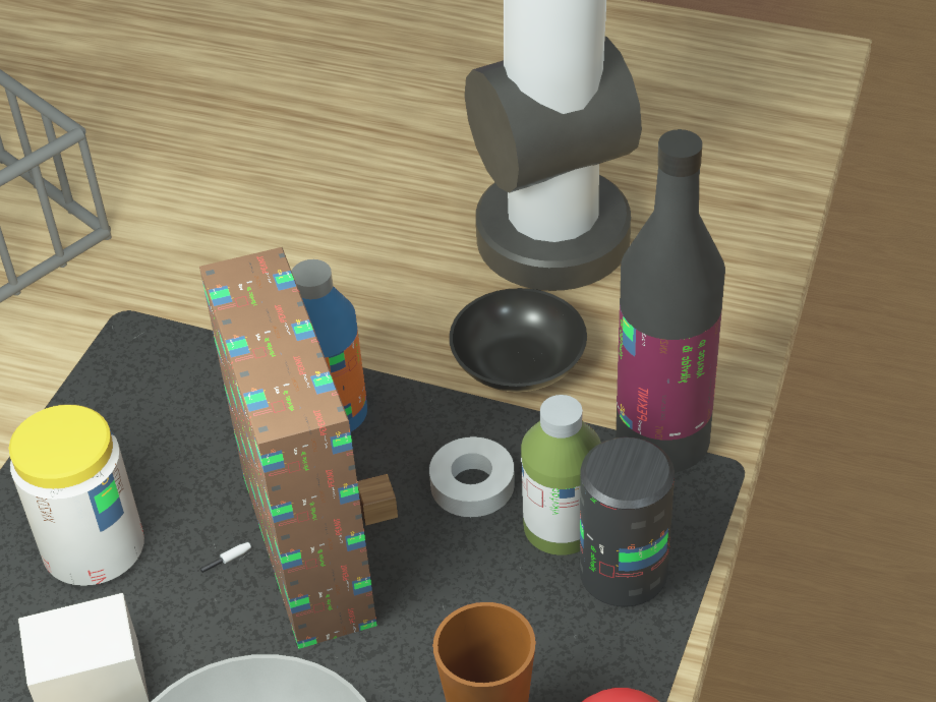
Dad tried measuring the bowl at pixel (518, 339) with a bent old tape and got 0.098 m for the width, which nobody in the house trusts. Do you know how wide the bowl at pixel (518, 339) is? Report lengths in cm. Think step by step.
Depth ≈ 145.6 cm
Edges: (450, 340), (586, 340)
Apparent size = 586 - 450 = 136 px
Focal length ≈ 1760 px
Real size = depth × apparent size / focal length = 145.6 × 136 / 1760 = 11.3 cm
